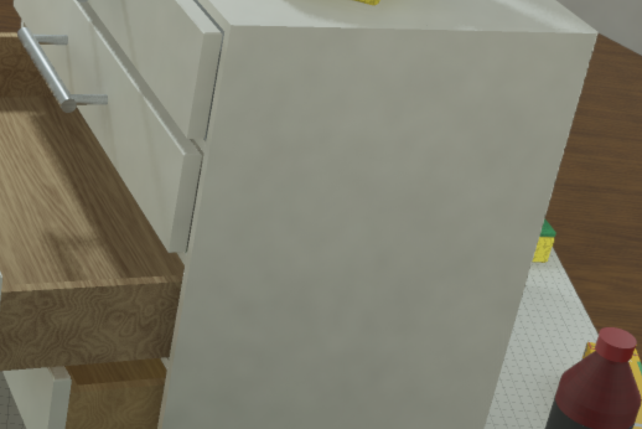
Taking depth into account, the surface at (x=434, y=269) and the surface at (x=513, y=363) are 40 cm apart.
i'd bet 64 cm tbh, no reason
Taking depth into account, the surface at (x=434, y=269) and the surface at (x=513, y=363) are 40 cm apart.
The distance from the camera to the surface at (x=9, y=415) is 124 cm.
